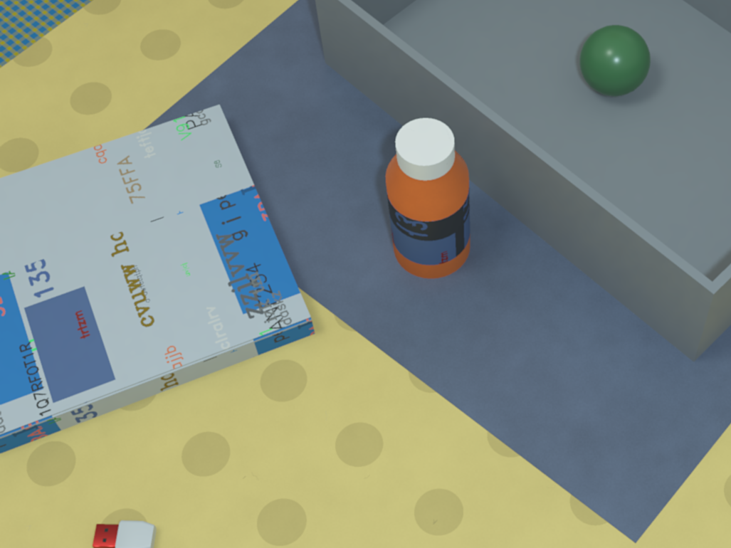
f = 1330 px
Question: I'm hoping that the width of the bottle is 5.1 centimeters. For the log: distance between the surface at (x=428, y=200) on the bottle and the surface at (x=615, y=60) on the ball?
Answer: About 16.6 centimeters.

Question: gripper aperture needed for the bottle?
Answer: roughly 4.3 centimeters

